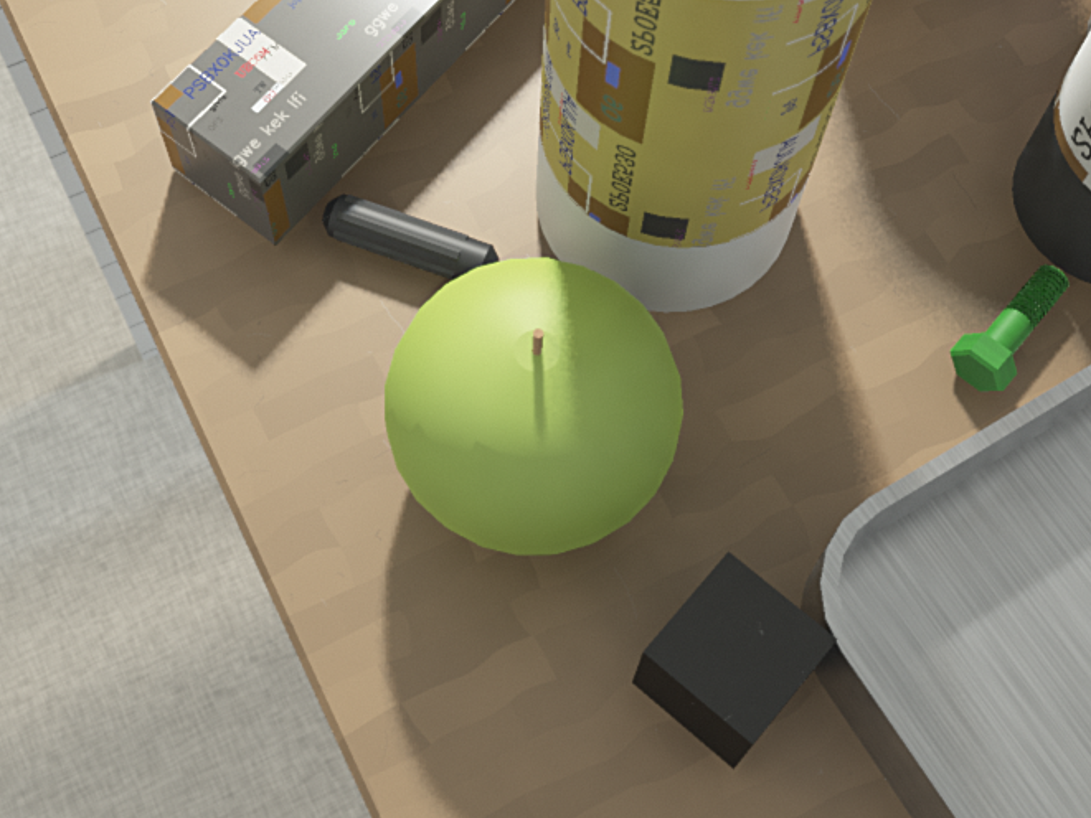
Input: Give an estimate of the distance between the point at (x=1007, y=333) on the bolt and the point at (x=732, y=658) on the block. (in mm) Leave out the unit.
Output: 129
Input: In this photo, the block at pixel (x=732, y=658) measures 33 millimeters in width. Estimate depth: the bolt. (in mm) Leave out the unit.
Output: 458
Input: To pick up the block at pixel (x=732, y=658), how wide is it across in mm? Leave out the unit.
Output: 33
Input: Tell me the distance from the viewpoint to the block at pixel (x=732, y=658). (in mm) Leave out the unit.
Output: 398
